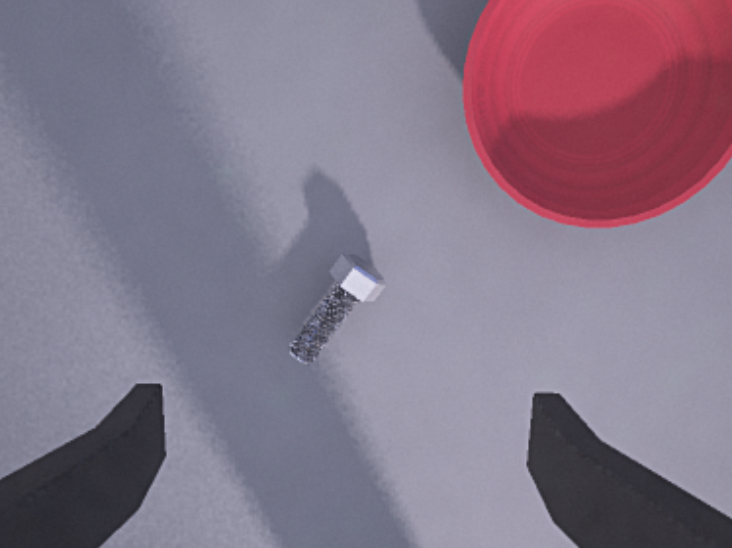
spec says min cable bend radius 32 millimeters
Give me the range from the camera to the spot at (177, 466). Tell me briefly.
Somewhere near 297 millimeters.

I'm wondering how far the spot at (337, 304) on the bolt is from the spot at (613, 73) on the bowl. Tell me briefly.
Just about 135 millimeters.

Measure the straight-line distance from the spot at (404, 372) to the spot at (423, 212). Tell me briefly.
Roughly 70 millimeters in a straight line.

